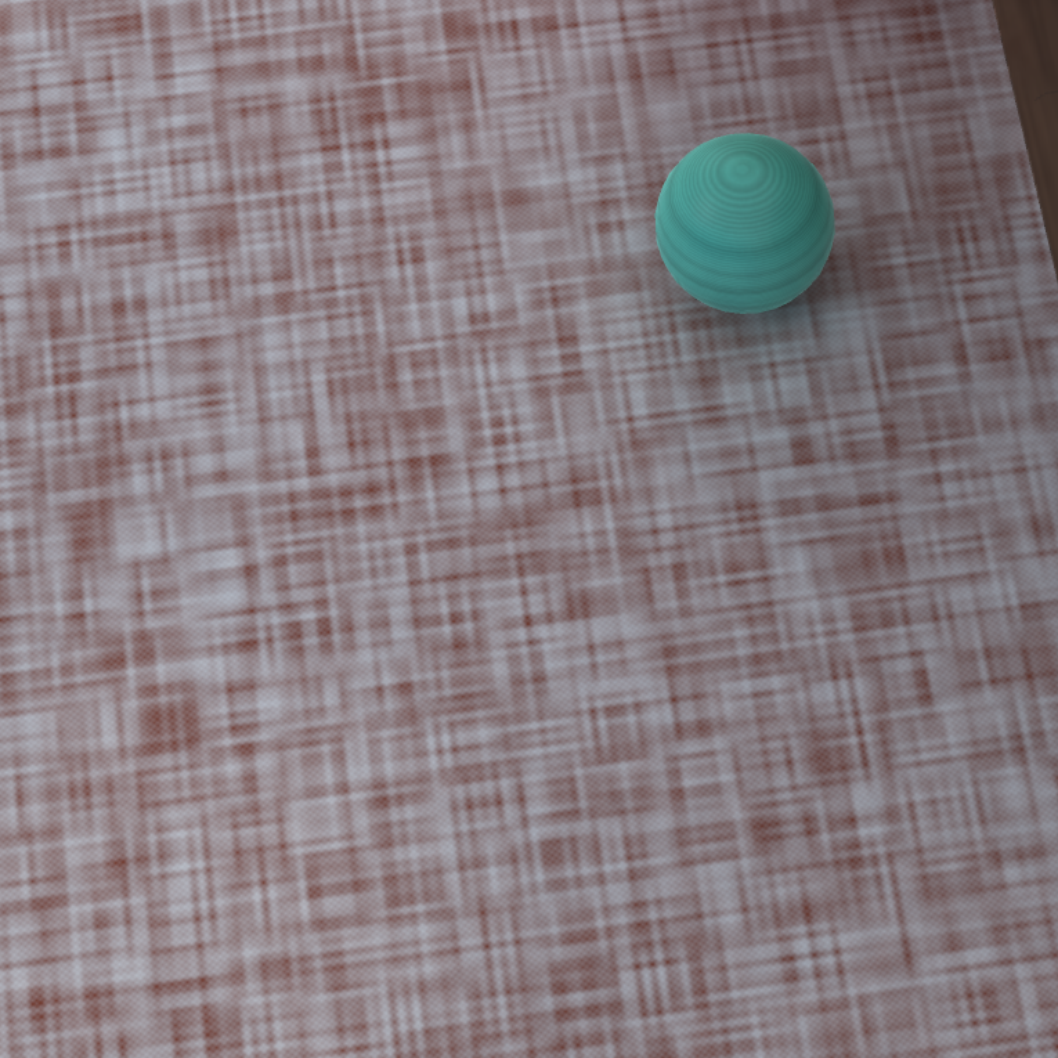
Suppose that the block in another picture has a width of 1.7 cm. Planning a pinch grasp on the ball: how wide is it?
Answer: 3.4 cm.
